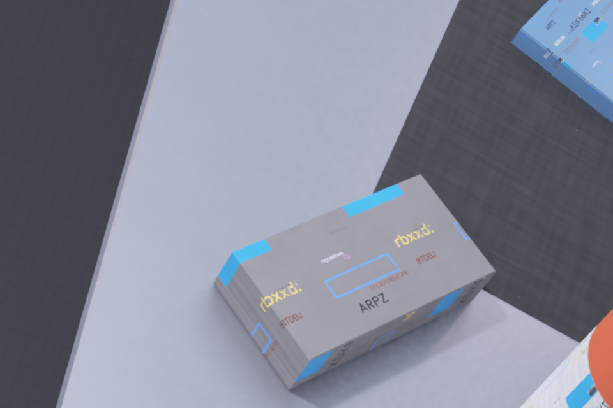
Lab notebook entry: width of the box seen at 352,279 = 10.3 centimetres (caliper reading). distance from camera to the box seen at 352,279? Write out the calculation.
True span ~ 10.3 cm, as given
Edge pixels: (324, 214), (386, 341)
Apparent span = sqrt((386 - 324)**2 + (341 - 214)**2) = 141 px
Focal length ~ 1760 px
Distance from the camera = focal length * true span / apparent span = 1760 * 10.3 / 141 = 128.6 cm
